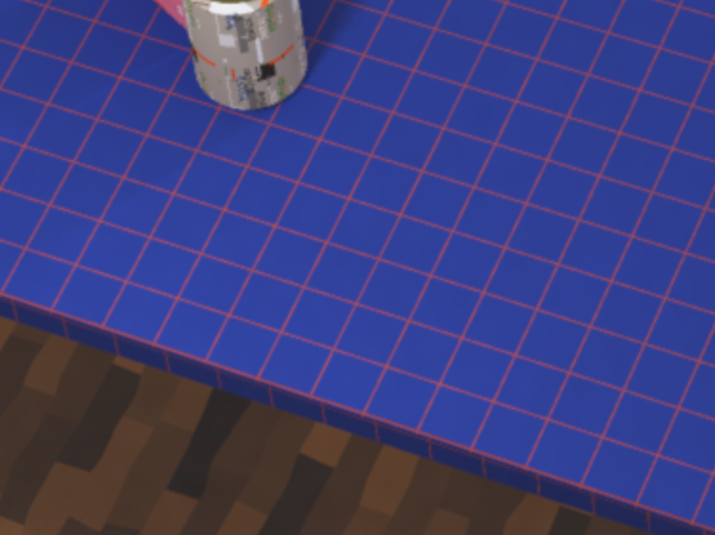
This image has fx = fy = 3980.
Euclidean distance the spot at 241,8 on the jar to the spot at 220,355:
0.2 m
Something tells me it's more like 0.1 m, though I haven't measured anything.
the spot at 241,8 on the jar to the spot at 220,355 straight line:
0.2 m
